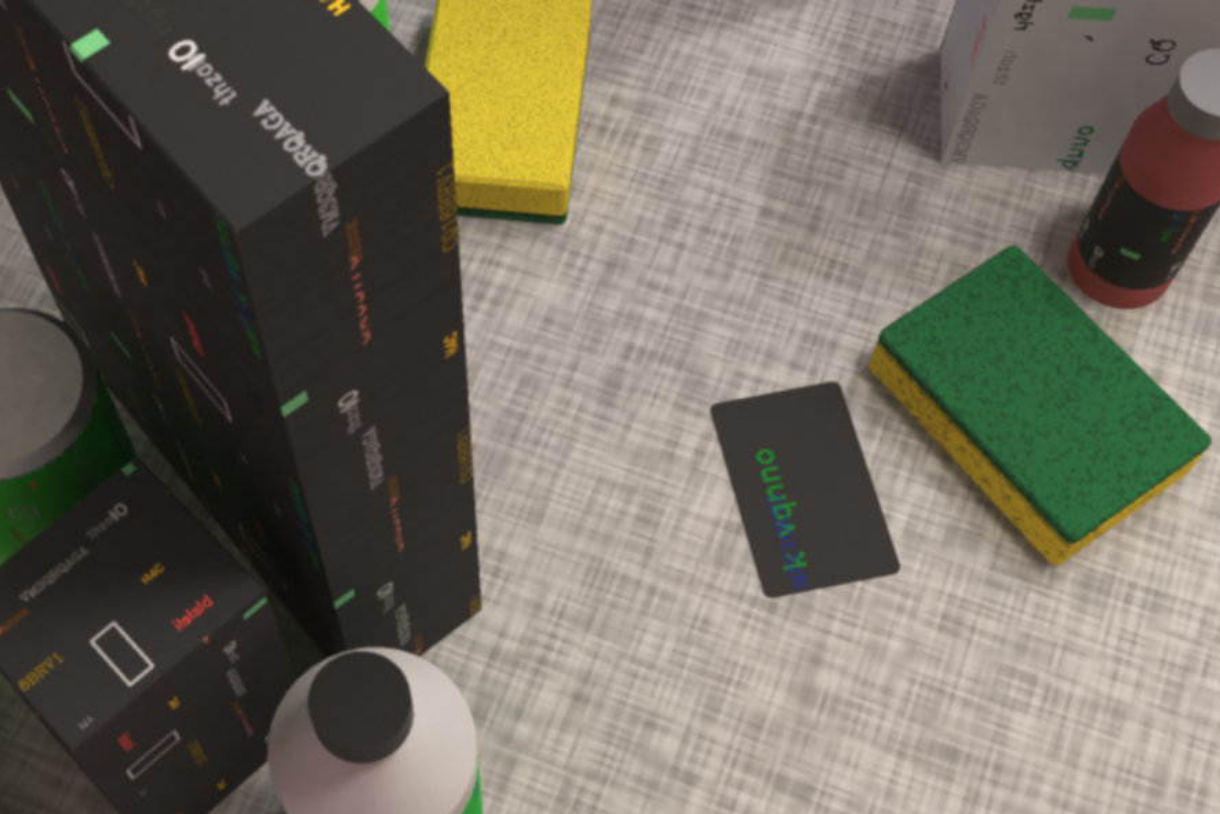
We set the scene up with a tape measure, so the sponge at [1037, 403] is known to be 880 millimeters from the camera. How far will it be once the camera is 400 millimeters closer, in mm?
480 millimeters

